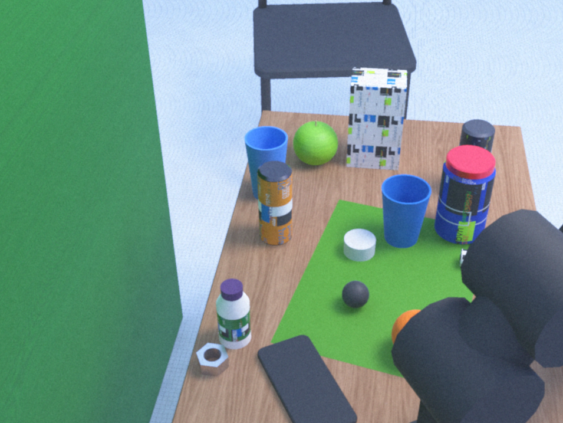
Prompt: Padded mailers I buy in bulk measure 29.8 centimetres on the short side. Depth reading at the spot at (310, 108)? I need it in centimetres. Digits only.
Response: 278.9

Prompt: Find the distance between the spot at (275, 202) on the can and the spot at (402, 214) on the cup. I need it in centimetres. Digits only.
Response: 19.5

